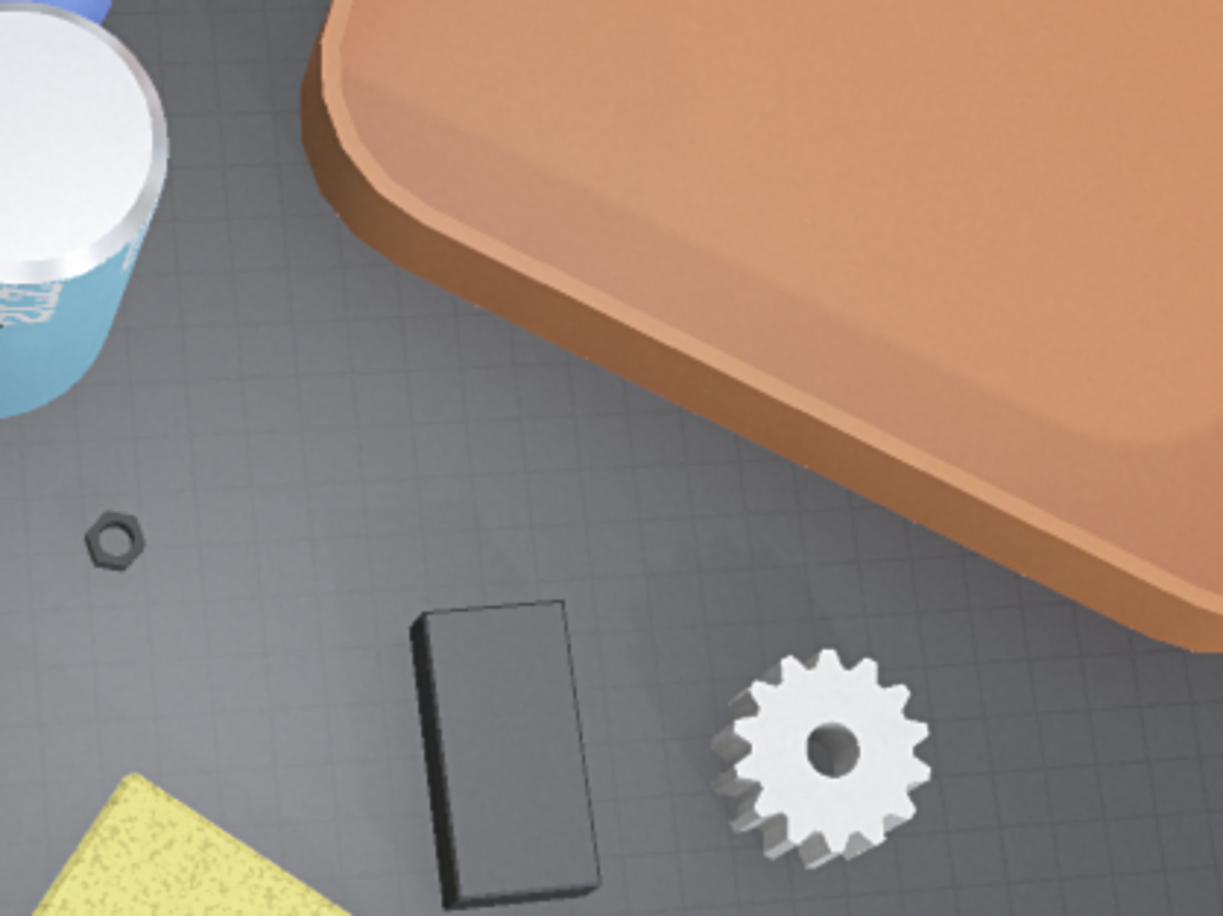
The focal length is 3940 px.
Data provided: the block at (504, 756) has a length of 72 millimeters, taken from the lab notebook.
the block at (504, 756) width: 38 millimeters
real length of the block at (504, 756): 72 millimeters
